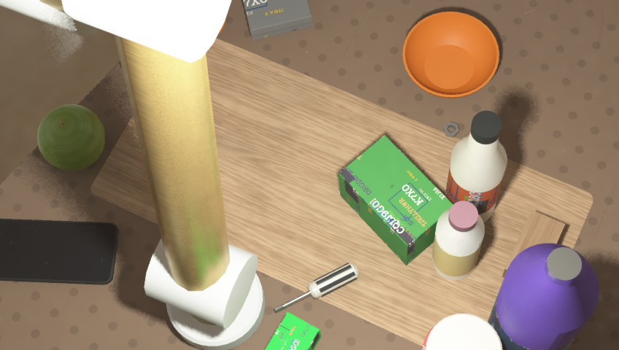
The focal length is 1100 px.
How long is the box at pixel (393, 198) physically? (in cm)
approximately 12.9 centimeters

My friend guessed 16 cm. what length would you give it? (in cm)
approximately 12.9 centimeters

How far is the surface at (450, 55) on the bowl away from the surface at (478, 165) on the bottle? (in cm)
approximately 27 centimeters

